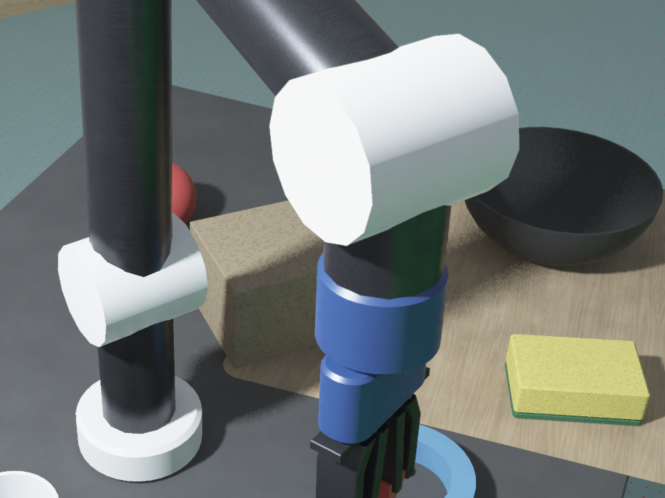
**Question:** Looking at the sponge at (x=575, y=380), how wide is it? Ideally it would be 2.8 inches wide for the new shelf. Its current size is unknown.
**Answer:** I'd estimate 2.9 inches.

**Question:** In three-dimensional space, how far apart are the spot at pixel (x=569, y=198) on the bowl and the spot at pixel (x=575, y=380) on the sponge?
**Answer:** roughly 12.3 inches

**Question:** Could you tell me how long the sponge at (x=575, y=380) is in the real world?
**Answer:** Around 4.4 inches, longest side.

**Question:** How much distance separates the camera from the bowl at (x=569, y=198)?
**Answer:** Depth: 48.6 inches.

